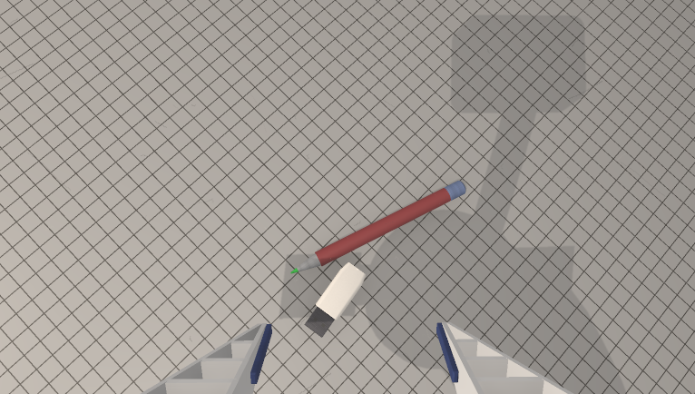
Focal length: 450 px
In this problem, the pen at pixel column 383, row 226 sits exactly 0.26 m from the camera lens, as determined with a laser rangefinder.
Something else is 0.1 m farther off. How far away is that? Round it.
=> 0.36 m
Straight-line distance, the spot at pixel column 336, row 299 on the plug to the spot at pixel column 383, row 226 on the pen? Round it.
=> 0.05 m
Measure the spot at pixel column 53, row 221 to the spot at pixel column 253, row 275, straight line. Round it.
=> 0.12 m
